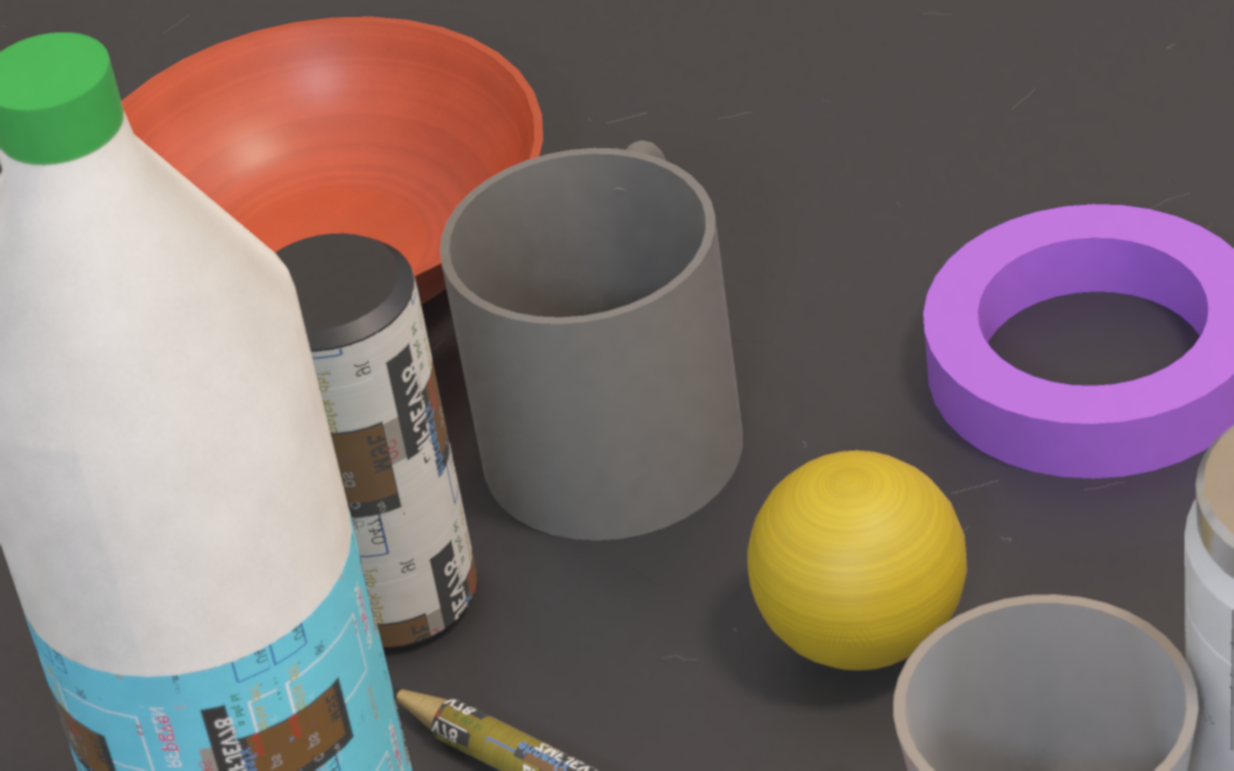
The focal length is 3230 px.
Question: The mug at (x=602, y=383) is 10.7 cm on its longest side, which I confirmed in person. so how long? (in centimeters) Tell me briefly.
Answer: I'll go with the given 10.7 cm.

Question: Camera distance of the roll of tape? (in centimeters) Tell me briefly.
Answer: It's 86.7 cm away.

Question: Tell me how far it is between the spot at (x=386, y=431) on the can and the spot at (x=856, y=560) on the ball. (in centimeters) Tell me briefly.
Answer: Straight line: 12.2 cm.

